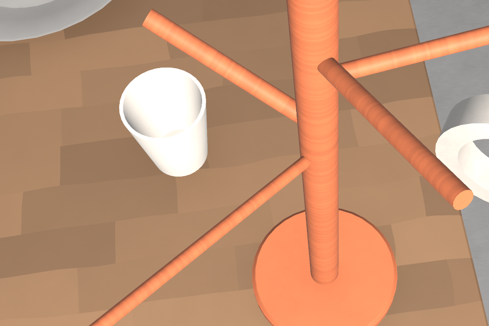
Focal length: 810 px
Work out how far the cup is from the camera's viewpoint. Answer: approx. 27.6 in
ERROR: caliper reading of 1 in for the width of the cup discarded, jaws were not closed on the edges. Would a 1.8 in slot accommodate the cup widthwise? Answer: nope
